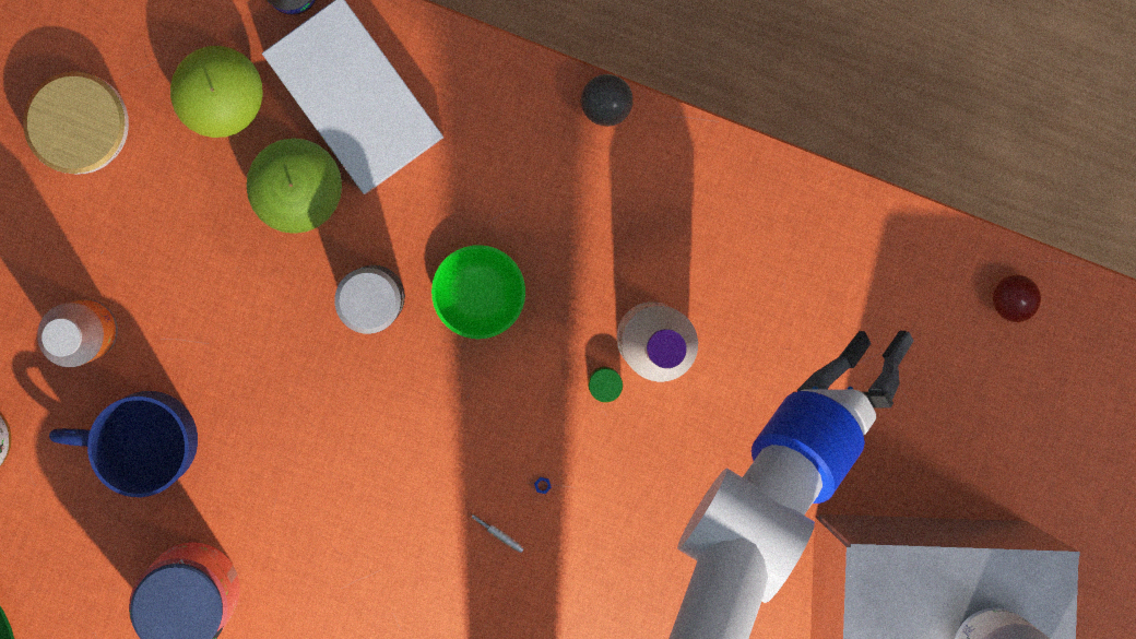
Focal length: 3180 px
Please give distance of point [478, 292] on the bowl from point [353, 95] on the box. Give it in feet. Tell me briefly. About 0.6 feet.
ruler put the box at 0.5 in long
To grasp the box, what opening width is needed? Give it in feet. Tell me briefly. Something like 0.3 feet.
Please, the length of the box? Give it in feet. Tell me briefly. It looks closer to 0.5 feet, so I'd double-check that 0.5 in.
